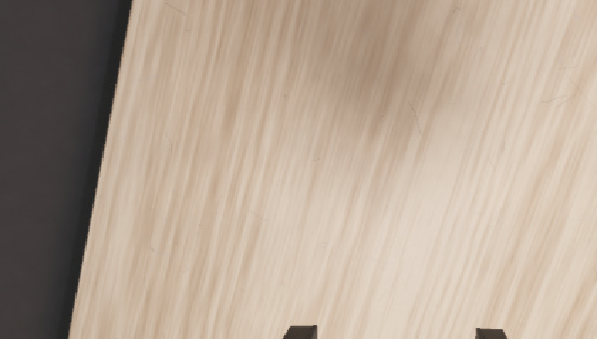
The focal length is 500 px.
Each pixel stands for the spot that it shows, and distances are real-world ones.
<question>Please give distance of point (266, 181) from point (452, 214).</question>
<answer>Looks like 152mm.</answer>
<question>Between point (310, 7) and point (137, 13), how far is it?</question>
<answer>About 130mm, straight-line.</answer>
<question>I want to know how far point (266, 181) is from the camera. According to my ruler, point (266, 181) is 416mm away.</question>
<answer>No need to estimate: it's 416mm.</answer>
